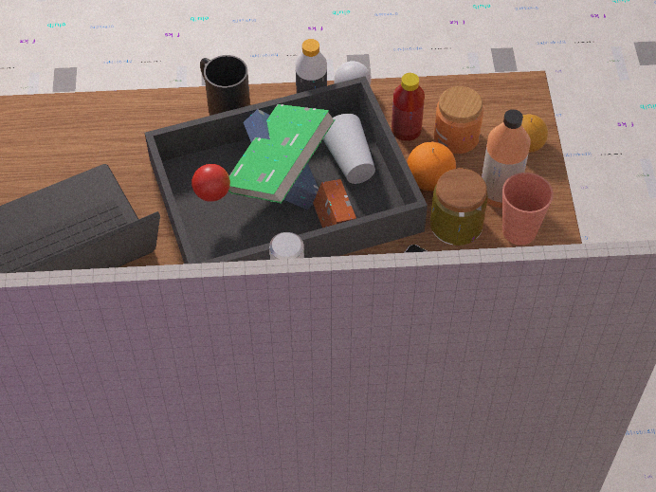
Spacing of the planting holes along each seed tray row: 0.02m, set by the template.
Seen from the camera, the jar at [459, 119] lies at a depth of 2.13m.
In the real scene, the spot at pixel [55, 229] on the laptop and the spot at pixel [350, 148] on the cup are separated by 0.51m, point to point.
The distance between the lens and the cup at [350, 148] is 2.13m.
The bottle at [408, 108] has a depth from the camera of 2.15m.
